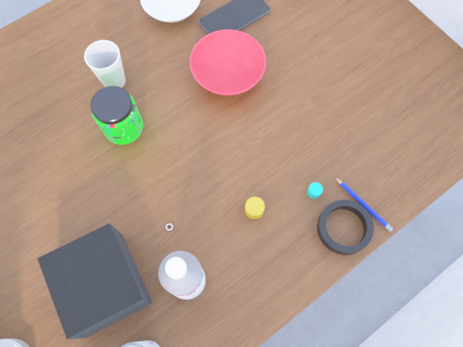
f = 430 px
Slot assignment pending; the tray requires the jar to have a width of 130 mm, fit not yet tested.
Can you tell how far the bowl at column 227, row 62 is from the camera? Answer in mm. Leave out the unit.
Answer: 941
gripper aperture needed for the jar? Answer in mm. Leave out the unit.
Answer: 77
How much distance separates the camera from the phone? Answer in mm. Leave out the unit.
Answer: 979
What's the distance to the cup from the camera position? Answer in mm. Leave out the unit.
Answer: 895
